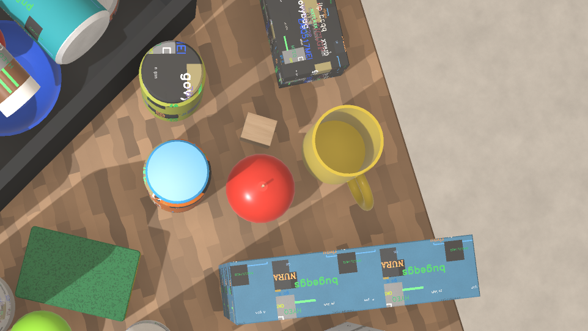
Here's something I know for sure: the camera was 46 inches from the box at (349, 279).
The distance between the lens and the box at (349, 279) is 46 inches.
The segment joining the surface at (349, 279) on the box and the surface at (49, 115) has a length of 17.4 inches.
